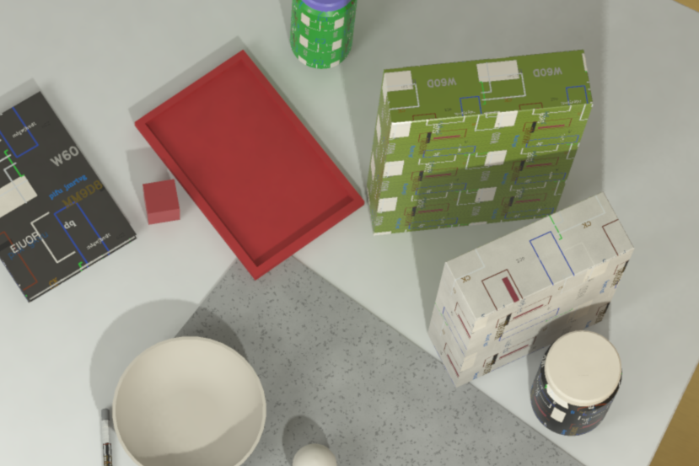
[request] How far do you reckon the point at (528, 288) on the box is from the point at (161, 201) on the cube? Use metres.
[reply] roughly 0.42 m
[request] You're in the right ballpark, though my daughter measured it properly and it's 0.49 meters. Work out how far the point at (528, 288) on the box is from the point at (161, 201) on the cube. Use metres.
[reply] 0.49 m
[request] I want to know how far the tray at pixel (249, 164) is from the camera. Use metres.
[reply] roughly 3.11 m
